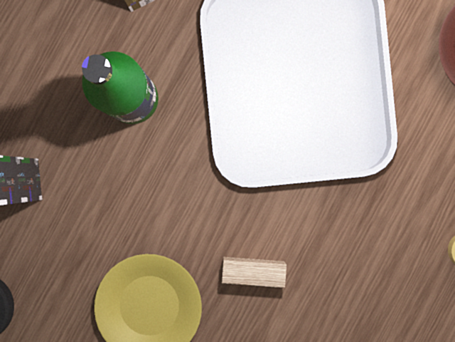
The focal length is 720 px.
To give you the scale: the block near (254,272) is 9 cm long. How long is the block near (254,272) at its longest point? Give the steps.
Physical size = 9.0 cm (given)
Answer: 9.0 cm
